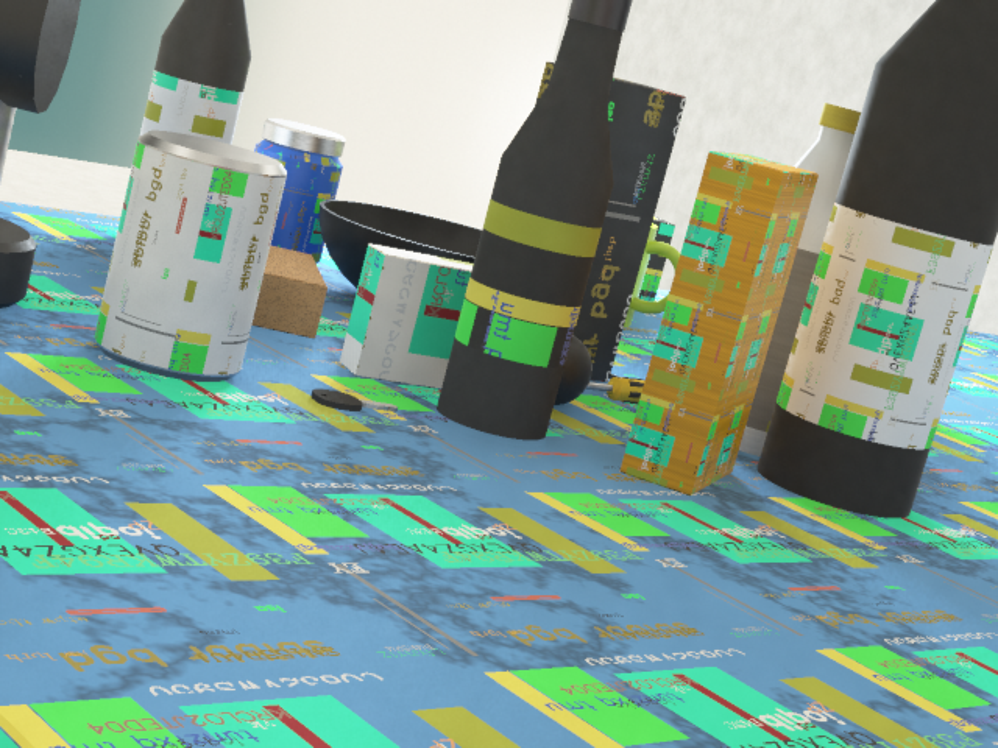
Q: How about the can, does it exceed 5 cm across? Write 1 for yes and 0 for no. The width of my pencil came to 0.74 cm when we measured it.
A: 1
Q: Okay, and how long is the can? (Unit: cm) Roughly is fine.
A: 12
